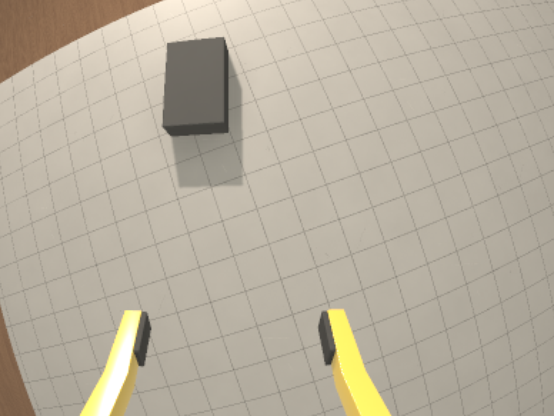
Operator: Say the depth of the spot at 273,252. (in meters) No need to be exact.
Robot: 0.38 m
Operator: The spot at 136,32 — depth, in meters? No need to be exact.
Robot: 0.42 m
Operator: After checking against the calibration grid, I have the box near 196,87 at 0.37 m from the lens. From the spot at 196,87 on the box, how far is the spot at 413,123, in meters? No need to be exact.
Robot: 0.24 m
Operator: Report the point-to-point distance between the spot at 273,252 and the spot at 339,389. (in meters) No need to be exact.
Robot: 0.27 m
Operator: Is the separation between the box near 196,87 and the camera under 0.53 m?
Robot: yes
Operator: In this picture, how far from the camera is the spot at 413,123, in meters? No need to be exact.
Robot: 0.4 m
